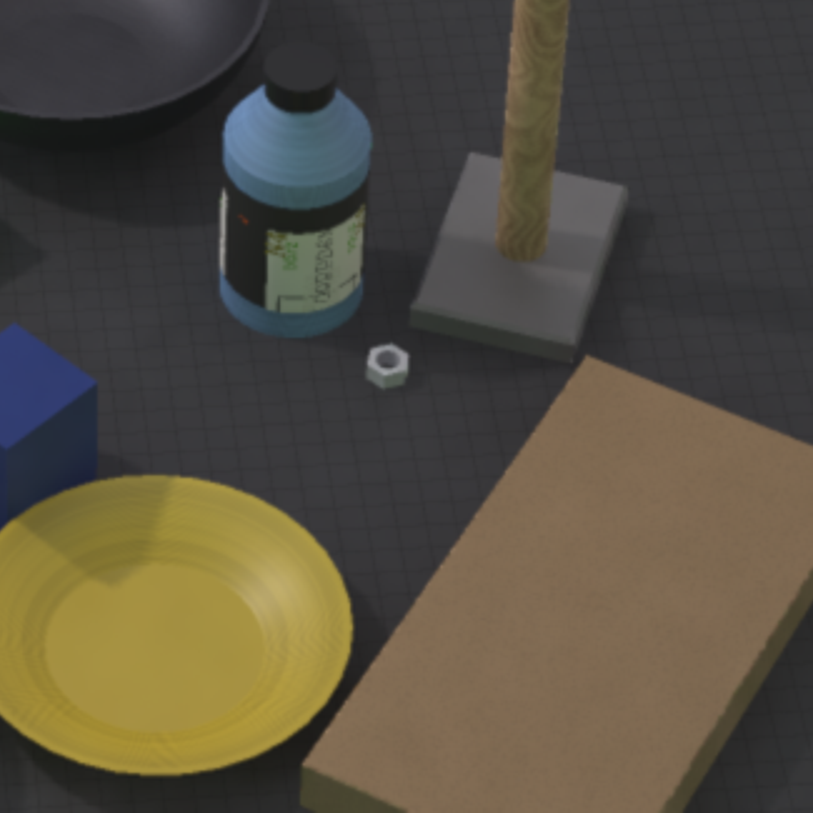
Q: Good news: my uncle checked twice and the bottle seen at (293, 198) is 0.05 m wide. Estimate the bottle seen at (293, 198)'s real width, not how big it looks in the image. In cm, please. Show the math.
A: Real size = 5.0 cm (as stated)
There's nothing to calculate: the width is 5.0 cm.
